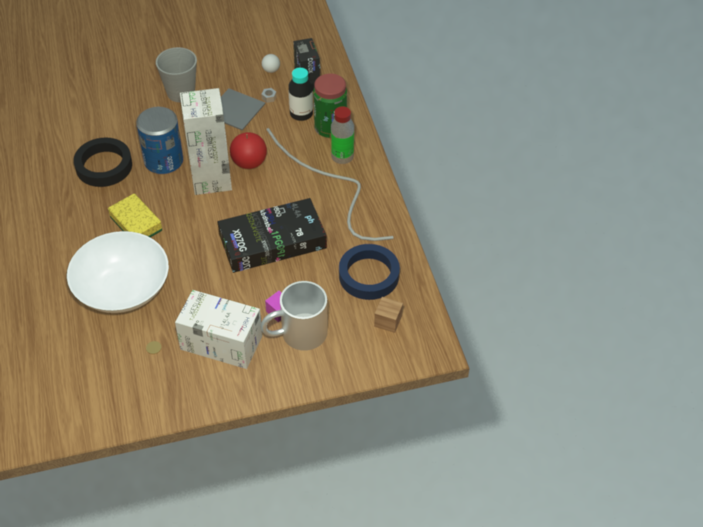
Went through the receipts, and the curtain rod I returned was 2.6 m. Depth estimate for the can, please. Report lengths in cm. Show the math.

Physical span ≈ 12.4 cm
Edge pixels: (154, 107), (165, 173)
Apparent span = √((165 - 154)² + (173 - 107)²) = 67 px
Focal length ≈ 1120 px
Depth = focal length · physical span / apparent span = 1120 · 12.4 / 67 = 207.3 cm
